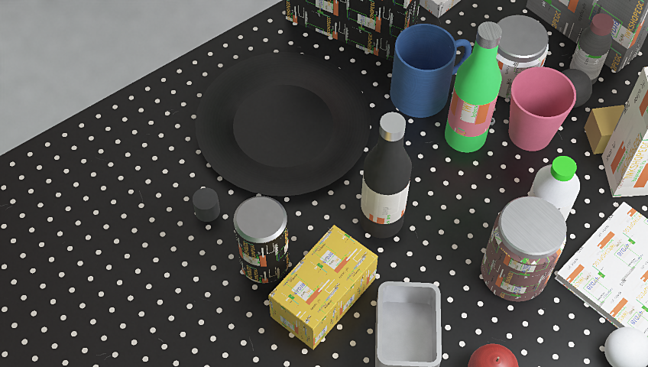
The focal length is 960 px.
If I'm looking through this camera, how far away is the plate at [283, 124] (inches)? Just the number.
54.8
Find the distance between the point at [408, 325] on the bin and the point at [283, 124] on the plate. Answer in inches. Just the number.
14
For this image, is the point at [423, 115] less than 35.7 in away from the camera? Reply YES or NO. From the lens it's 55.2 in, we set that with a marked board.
NO
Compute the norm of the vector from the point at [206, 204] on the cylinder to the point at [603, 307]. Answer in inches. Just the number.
21.1
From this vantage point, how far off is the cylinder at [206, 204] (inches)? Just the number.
50.7
